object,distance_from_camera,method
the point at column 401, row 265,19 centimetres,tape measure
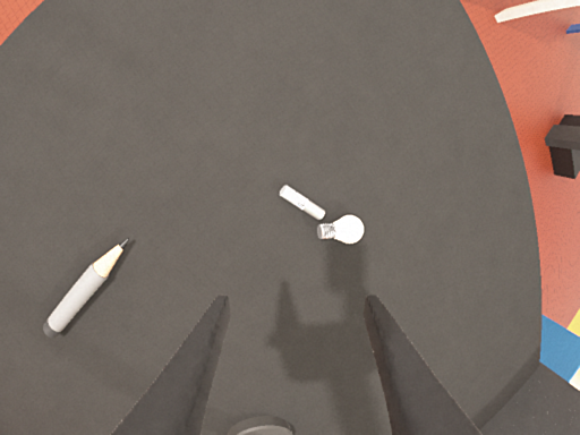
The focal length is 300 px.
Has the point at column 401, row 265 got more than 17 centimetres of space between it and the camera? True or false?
true
